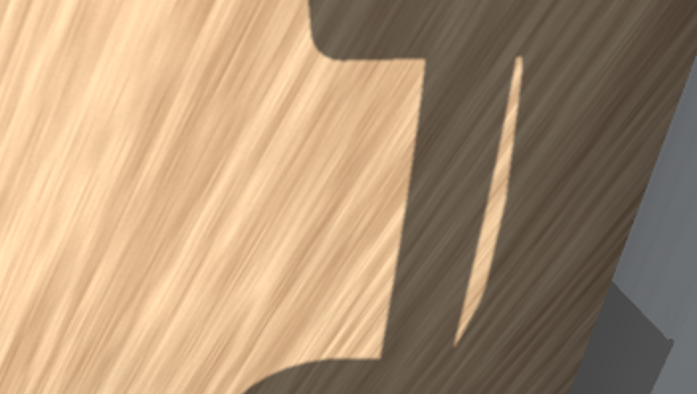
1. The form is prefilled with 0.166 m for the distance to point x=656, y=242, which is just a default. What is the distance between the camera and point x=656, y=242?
About 0.202 m.
